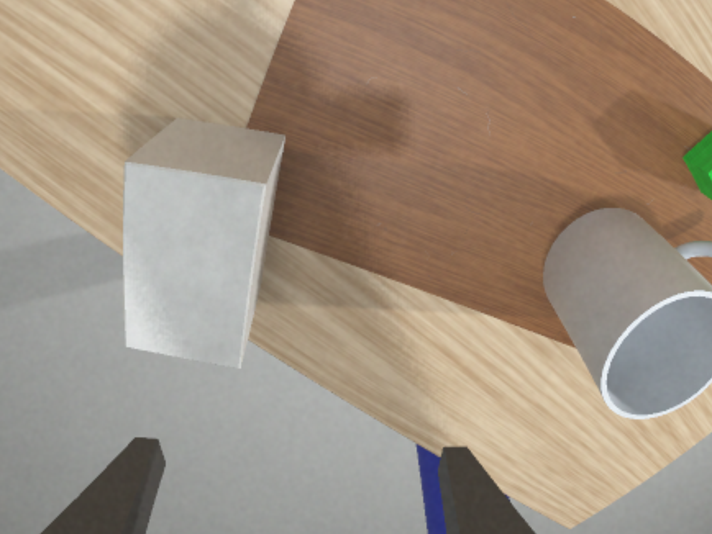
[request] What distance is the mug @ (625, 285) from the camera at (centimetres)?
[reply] approx. 24 centimeters
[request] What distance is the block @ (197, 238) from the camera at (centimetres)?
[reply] approx. 21 centimeters
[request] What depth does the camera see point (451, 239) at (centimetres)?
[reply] approx. 30 centimeters
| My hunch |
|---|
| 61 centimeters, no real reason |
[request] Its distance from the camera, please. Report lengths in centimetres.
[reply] approx. 30 centimeters
